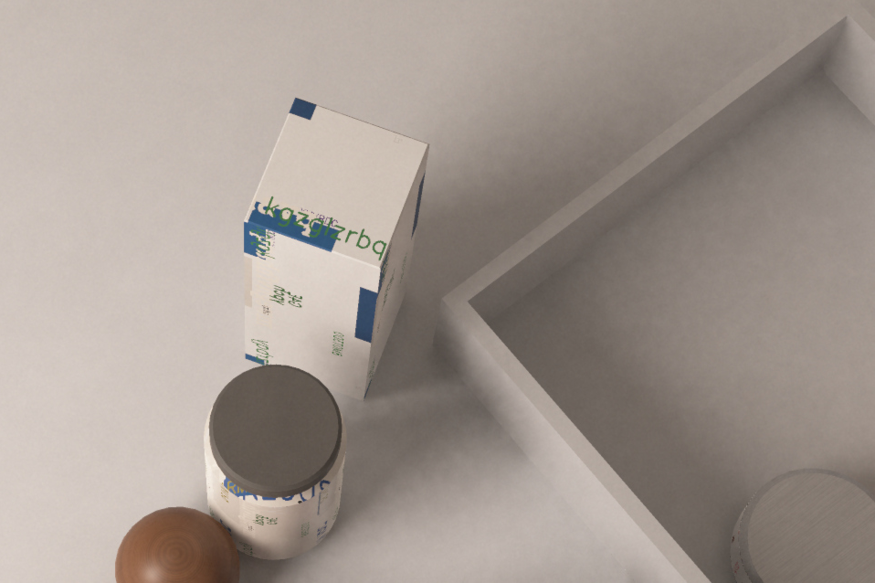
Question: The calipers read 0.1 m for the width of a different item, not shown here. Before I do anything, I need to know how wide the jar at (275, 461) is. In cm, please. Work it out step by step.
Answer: Distance ≈ 127.9 cm
Edges: (205, 462), (343, 462)
Size in pixels = 343 - 205 = 138 px
Focal length ≈ 2510 px
Real size = distance × size in pixels / focal length = 127.9 × 138 / 2510 = 7.0 cm
